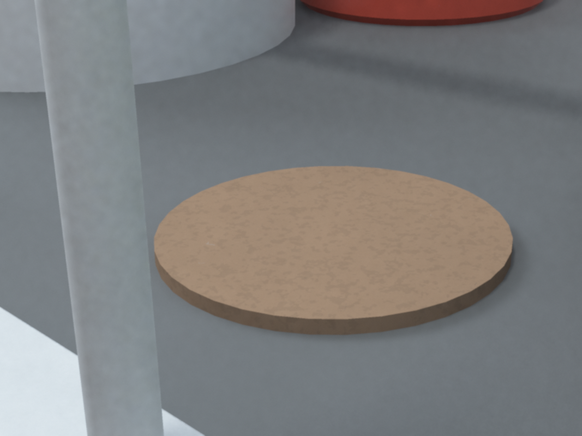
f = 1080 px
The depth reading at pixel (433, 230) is 0.278 m.
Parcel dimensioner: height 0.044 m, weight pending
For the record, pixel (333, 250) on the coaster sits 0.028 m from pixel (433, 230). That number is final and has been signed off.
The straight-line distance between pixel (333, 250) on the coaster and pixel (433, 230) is 0.028 m.
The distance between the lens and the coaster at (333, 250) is 0.265 m.
